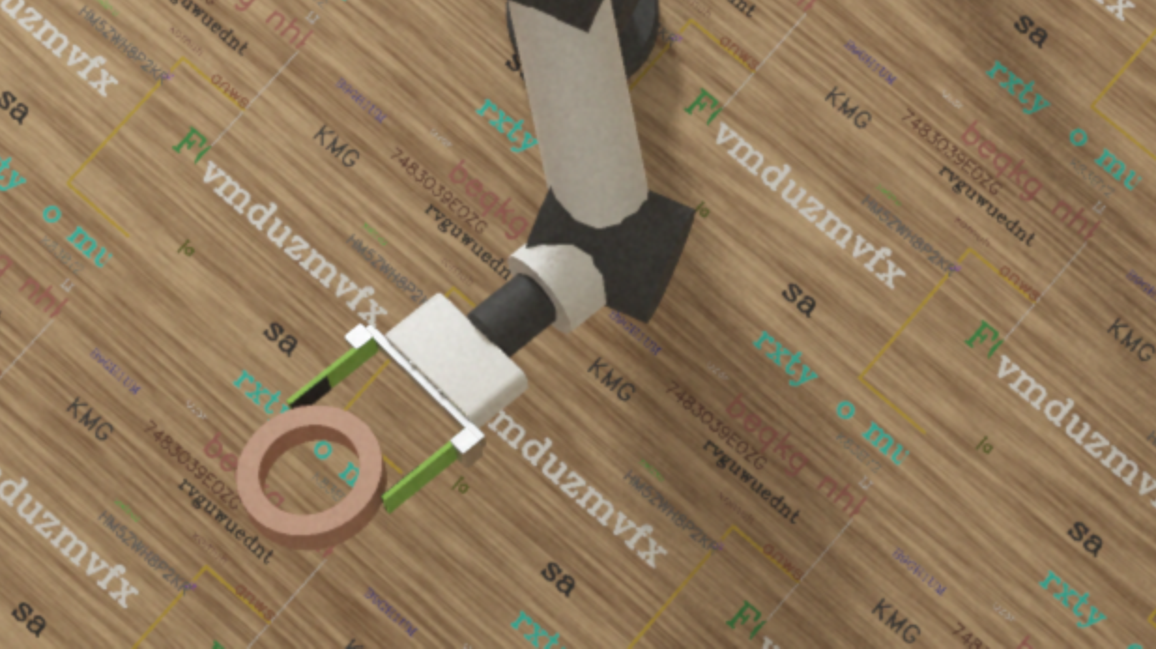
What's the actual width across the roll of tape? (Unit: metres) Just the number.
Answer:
0.11
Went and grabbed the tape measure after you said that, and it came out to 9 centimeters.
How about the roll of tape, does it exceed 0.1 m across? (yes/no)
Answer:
no
